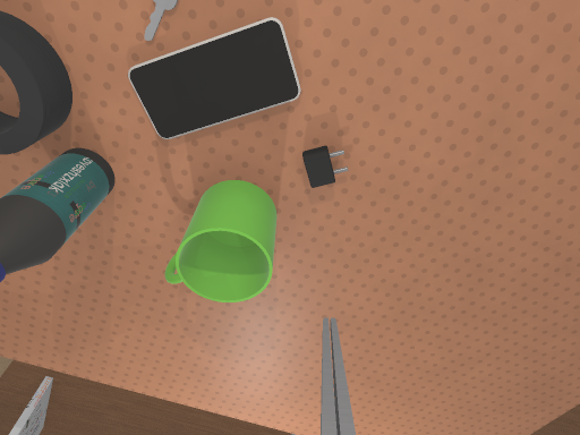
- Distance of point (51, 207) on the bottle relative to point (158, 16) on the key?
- 182 mm.
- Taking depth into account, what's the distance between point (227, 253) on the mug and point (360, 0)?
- 284 mm.
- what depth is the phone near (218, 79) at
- 331 mm.
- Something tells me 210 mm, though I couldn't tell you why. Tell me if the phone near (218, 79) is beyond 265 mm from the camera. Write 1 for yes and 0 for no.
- 1
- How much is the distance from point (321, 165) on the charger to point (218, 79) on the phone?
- 125 mm.
